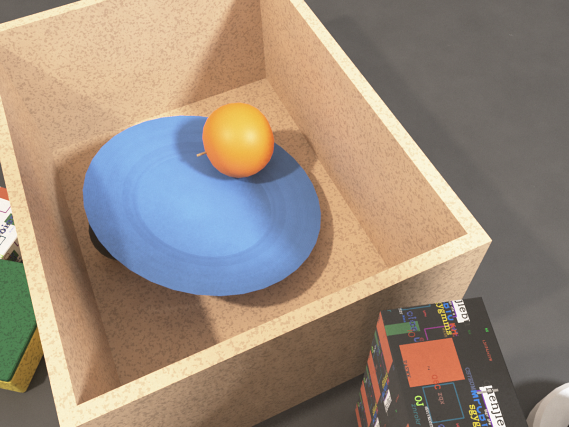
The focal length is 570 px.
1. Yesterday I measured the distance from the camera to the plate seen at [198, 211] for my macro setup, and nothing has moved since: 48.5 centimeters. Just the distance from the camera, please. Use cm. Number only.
48.5
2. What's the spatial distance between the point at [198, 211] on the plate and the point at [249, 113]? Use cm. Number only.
9.3
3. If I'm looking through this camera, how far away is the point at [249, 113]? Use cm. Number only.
48.2
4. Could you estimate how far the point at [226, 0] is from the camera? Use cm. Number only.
53.5
